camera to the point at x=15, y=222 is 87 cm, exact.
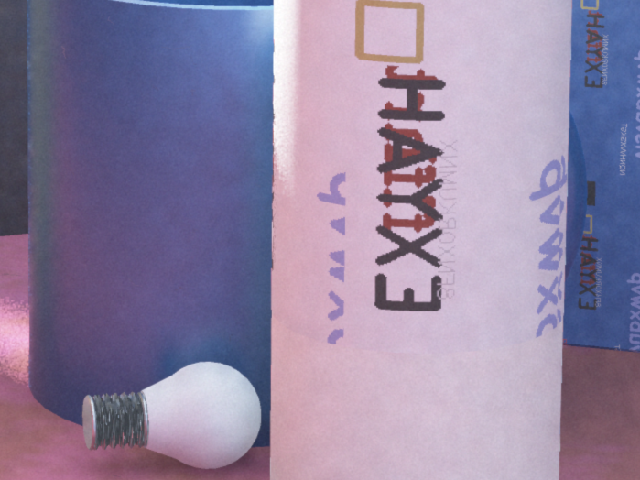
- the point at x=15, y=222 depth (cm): 87
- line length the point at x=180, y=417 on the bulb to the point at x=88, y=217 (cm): 3.9
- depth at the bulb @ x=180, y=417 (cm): 73.4
